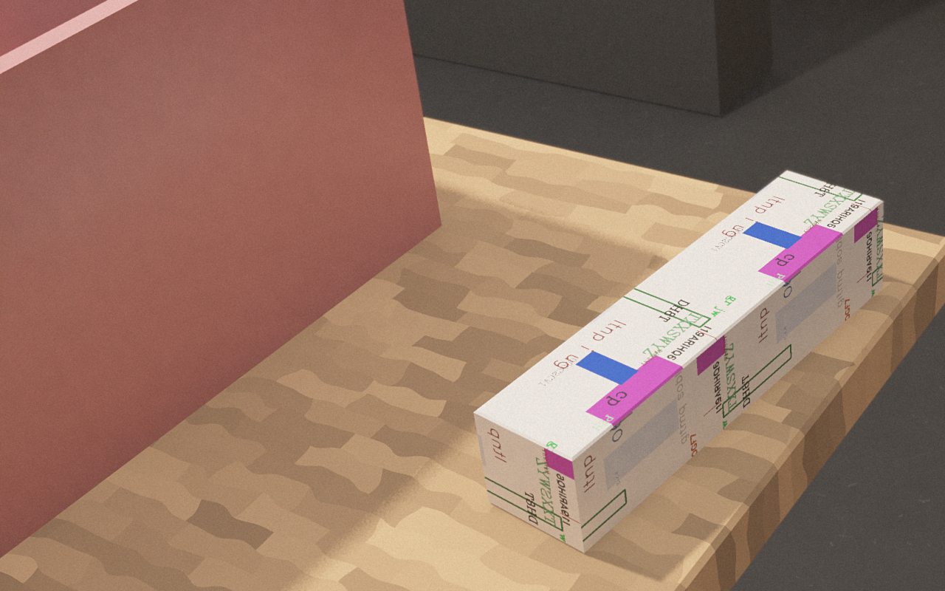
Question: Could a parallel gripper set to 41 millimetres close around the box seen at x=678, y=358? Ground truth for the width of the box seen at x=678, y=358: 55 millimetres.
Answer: no

